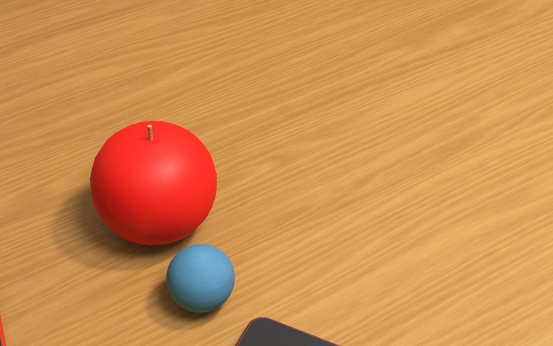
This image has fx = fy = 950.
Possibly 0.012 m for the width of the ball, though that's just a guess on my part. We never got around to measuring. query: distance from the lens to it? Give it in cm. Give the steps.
Real size ≈ 3.9 cm
Edges: (166, 278), (234, 278)
Size in pixels = 234 − 166 = 68 px
Depth = focal length × real size / size in pixels = 950 × 3.9 / 68 = 54.5 cm
